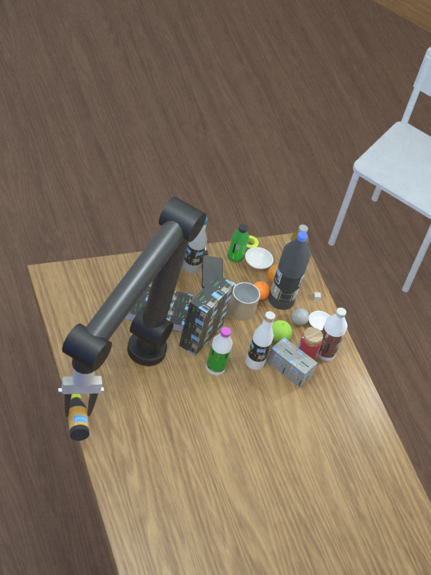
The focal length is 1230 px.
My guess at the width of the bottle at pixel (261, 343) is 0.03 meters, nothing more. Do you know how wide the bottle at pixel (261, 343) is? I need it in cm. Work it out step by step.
Distance ≈ 373.9 cm
Edges: (252, 337), (271, 343)
Apparent span = √((271 - 252)² + (343 - 337)²) = 20 px
True span = distance · apparent span / focal length = 373.9 · 20 / 1230 = 6.1 cm
